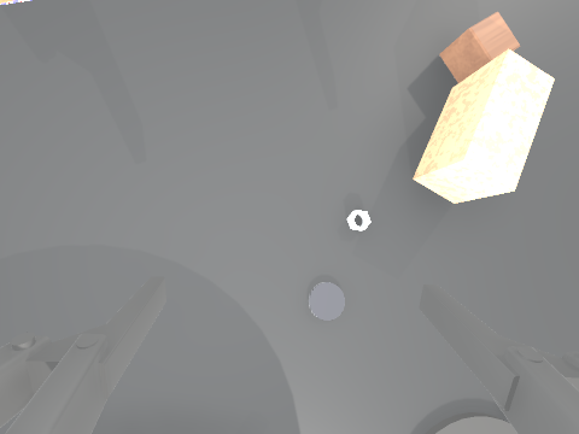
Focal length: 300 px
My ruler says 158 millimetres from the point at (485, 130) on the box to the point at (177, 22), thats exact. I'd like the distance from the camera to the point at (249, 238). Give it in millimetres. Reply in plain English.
The point at (249, 238) is at a depth of 147 millimetres.
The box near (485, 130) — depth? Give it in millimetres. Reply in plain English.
The range from the camera to the box near (485, 130) is 143 millimetres.
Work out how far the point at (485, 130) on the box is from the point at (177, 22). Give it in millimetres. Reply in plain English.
The straight-line distance between the point at (485, 130) on the box and the point at (177, 22) is 158 millimetres.
